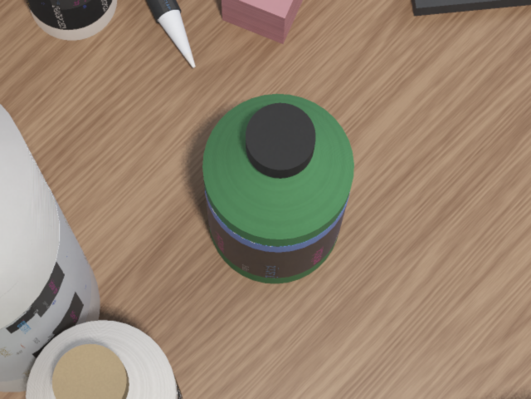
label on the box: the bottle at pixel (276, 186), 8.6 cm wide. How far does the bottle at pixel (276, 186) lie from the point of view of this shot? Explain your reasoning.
Real span = 8.6 cm (from the question)
Opposite edges: (206, 195), (352, 181)
Span in the image = sqrt((352 - 206)^2 + (195 - 181)^2) = 147 px
Focal length: about 1350 px
Distance = focal length * real span / span in the image = 1350 * 8.6 / 147 = 79.0 cm
